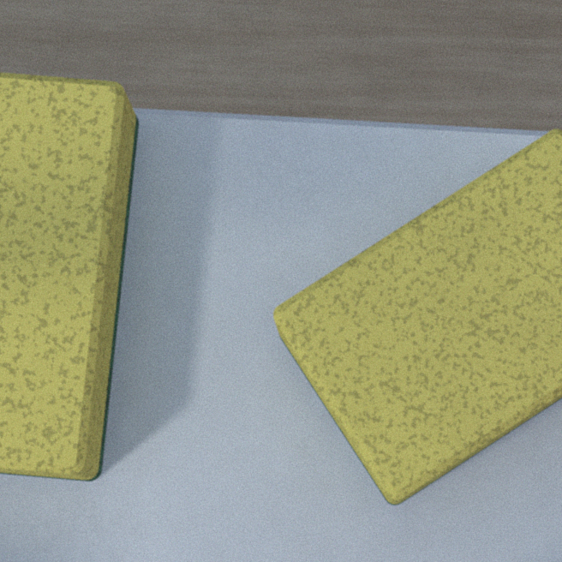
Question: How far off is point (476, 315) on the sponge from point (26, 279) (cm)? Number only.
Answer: 11.8

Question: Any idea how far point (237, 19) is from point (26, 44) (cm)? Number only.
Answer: 14.4

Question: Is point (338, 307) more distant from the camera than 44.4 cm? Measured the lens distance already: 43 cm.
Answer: no

